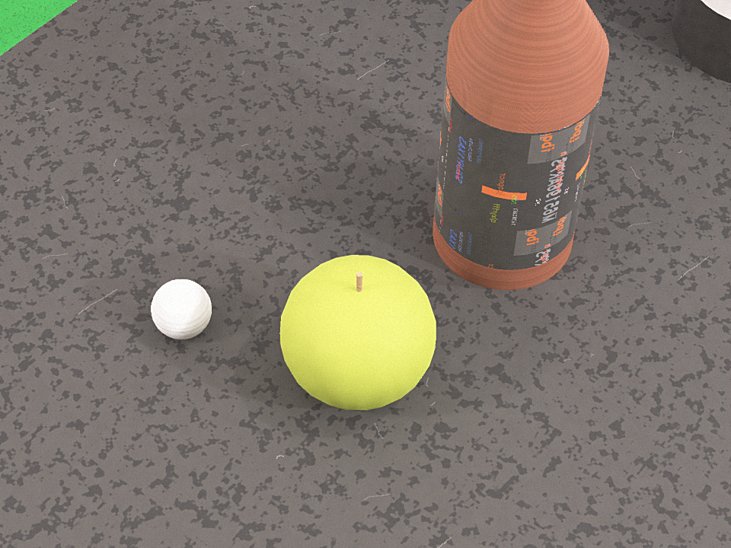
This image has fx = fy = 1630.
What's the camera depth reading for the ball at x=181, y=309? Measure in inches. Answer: 27.4 inches
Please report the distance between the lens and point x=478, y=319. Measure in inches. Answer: 28.5 inches
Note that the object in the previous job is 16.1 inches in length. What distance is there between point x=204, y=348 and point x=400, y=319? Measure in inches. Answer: 4 inches
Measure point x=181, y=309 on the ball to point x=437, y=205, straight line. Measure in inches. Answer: 4.9 inches
